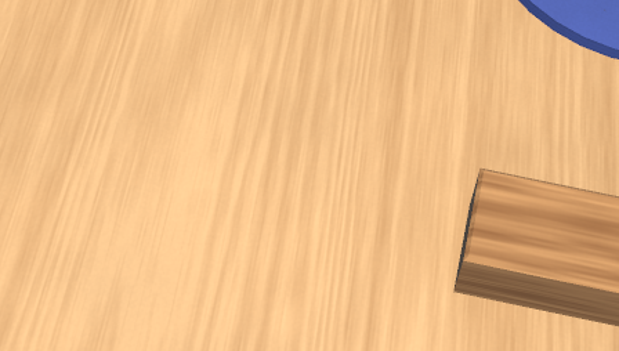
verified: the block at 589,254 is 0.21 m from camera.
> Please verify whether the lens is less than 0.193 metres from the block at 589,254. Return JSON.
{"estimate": false}
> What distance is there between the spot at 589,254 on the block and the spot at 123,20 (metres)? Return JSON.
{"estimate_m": 0.153}
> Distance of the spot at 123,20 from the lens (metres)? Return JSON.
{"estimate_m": 0.275}
